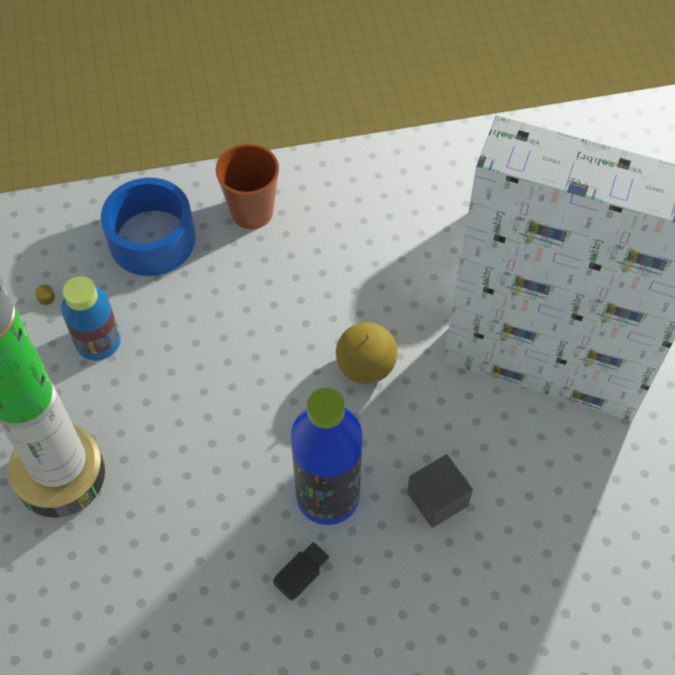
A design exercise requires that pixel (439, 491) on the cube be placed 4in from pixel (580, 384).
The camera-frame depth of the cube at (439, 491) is 40in.
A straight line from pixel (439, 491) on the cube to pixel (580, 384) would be 7in long.
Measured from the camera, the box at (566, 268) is 37in away.
